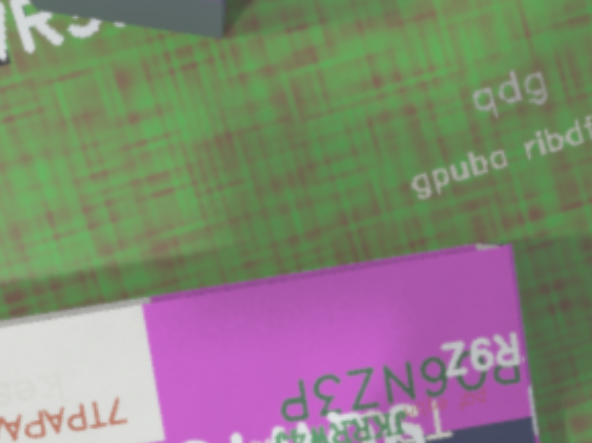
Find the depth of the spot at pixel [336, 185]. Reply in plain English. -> Measured from the camera, the spot at pixel [336, 185] is 22.9cm away.
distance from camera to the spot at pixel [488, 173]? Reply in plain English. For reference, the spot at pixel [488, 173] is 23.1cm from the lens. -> Relative to the camera, the spot at pixel [488, 173] sits at a depth of 23.1cm.
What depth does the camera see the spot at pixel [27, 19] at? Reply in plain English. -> The range from the camera to the spot at pixel [27, 19] is 22.4cm.
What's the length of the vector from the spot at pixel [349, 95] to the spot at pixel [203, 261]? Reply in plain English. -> Between the spot at pixel [349, 95] and the spot at pixel [203, 261], the distance is 4.7cm.
